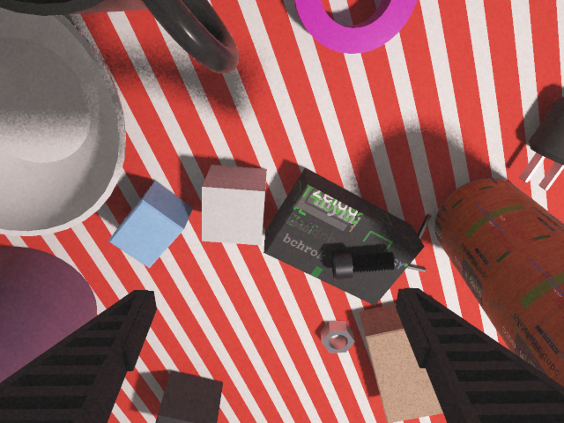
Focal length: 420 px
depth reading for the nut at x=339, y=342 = 28.7 centimetres.
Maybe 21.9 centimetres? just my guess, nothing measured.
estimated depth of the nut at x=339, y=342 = 28.7 centimetres.
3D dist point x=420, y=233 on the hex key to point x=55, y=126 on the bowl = 21.3 centimetres.
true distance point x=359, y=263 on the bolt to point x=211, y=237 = 7.9 centimetres.
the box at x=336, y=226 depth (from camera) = 22.2 centimetres.
